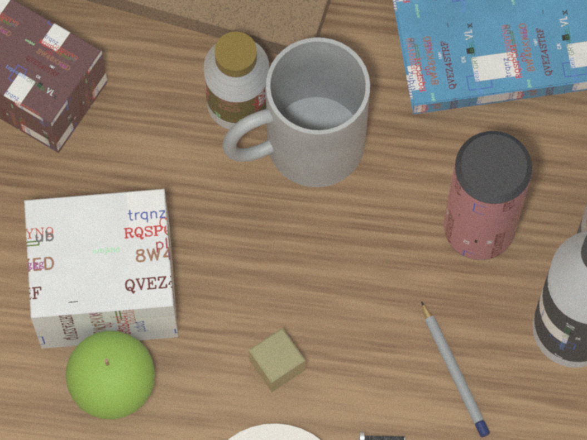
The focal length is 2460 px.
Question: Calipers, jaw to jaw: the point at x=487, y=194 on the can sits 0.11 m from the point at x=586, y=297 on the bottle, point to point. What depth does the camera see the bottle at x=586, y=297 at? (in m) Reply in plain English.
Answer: It's 1.81 m away.

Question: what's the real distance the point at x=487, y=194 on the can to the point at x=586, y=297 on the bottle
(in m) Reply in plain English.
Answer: The answer is 0.11 m.

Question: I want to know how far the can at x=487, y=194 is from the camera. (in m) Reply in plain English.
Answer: It's 1.85 m away.

